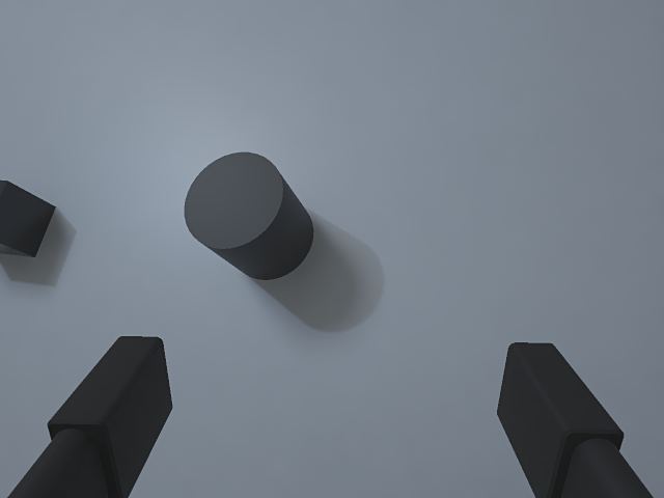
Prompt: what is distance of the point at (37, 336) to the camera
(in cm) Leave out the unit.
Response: 23.1

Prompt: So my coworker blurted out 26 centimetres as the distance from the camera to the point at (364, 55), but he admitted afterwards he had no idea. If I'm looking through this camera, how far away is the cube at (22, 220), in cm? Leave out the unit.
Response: 24.1

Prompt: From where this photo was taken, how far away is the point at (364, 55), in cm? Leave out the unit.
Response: 24.2

